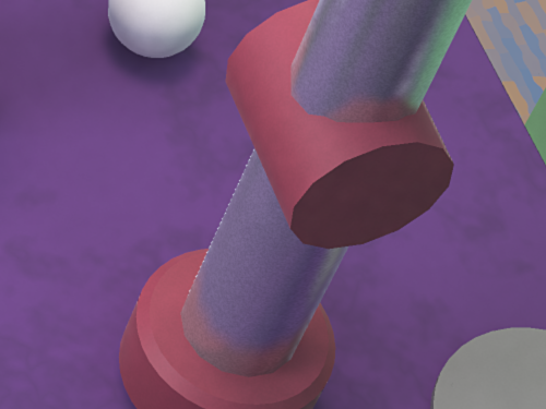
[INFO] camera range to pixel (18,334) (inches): 45
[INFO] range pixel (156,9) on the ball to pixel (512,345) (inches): 8
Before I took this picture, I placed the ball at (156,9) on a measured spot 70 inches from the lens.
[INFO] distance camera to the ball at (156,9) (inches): 70
